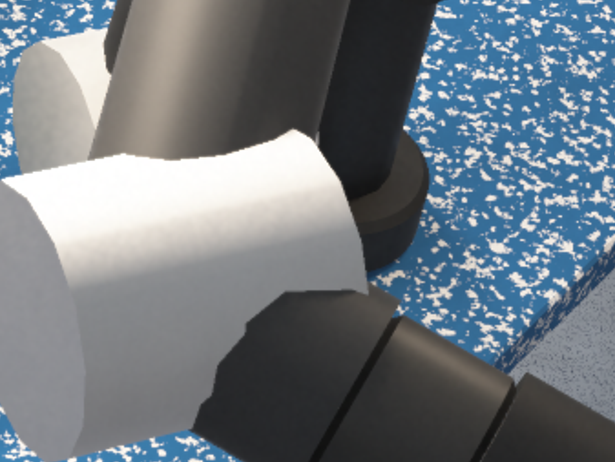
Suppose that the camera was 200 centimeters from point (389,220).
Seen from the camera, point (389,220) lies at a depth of 200 centimeters.
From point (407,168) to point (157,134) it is 63.4 centimeters.
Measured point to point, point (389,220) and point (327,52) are 53.7 centimeters apart.
